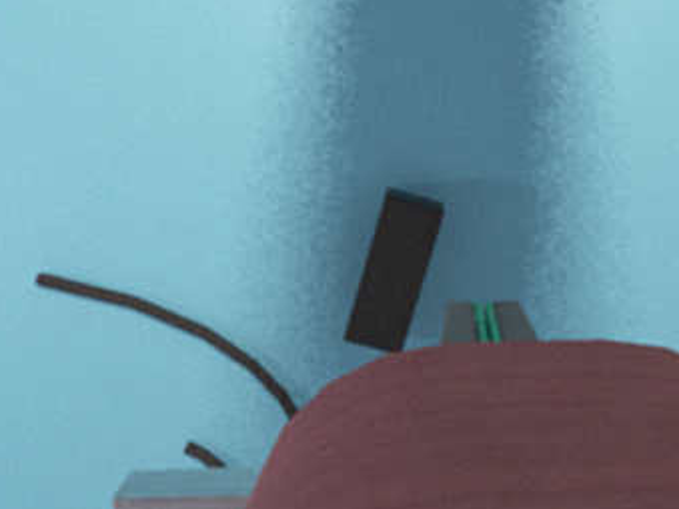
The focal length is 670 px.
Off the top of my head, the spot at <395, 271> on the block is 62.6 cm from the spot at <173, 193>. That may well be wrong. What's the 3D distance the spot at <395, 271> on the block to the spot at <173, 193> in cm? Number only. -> 13
